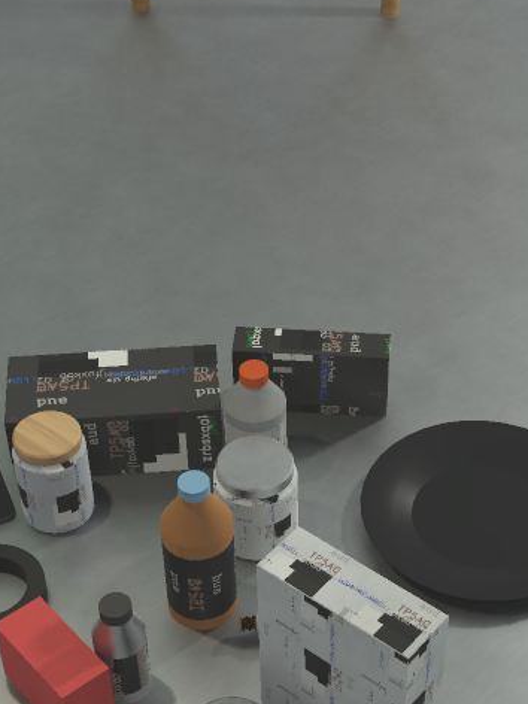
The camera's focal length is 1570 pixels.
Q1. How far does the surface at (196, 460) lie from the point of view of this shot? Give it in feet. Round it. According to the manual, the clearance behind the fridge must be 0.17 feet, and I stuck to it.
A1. The range from the camera to the surface at (196, 460) is 6 feet.

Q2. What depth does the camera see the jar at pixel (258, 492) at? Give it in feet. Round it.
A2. The jar at pixel (258, 492) is at a depth of 5 feet.

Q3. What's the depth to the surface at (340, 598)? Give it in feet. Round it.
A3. Along the camera's viewing axis, the surface at (340, 598) is 4 feet out.

